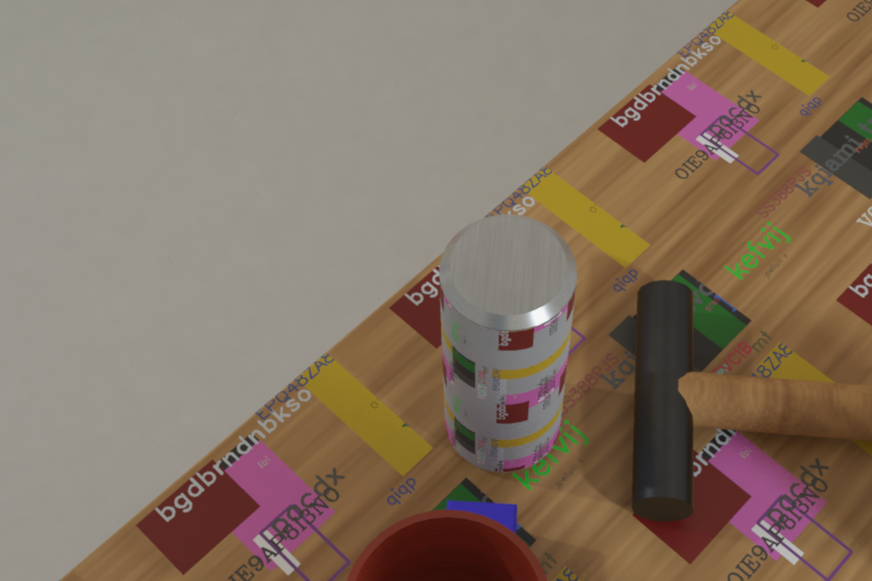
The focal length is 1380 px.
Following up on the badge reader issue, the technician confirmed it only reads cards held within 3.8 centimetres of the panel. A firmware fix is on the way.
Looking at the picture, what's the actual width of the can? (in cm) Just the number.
5.1
